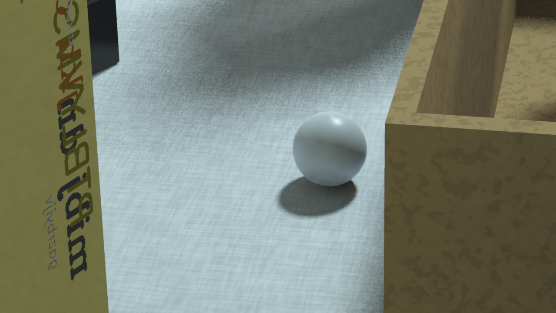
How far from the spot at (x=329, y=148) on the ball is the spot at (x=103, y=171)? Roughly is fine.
8 centimetres.
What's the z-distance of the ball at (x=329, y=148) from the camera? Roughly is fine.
66 centimetres.
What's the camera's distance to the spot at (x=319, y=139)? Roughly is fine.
66 centimetres.
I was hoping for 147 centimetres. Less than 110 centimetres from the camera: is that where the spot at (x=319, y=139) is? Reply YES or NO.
YES.
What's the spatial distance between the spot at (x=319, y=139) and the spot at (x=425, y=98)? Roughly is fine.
19 centimetres.
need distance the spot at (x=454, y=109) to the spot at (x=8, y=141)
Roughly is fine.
23 centimetres.
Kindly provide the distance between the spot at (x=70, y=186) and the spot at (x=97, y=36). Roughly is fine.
39 centimetres.
